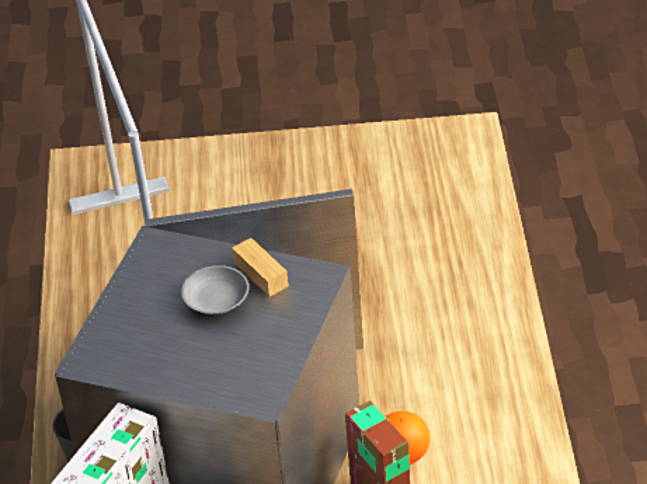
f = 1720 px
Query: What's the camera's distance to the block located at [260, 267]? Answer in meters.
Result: 2.2 m
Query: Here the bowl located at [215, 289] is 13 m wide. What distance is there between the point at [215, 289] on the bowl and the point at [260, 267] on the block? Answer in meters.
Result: 0.07 m
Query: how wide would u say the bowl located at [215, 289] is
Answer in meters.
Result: It looks closer to 0.08 m, so I'd double-check that 13 m.
